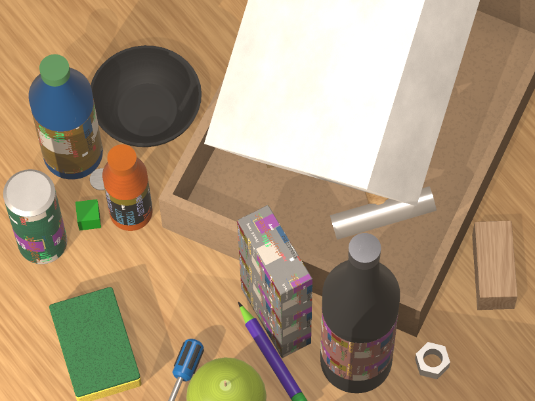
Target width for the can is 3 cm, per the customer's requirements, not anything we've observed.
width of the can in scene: 5 cm
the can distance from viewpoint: 219 cm
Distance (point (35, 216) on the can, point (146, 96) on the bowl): 26 cm
